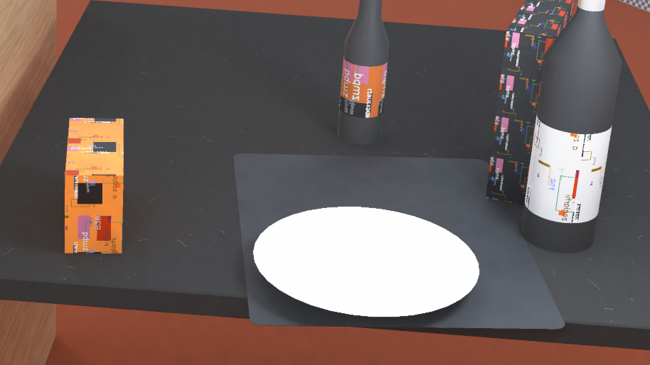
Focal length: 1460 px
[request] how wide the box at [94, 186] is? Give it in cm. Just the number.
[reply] 6
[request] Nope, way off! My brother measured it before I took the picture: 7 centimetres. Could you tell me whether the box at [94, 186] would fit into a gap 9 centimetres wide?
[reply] Yes
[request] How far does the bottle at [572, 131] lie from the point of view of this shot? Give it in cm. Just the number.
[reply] 183
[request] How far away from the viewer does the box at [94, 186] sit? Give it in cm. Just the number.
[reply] 178
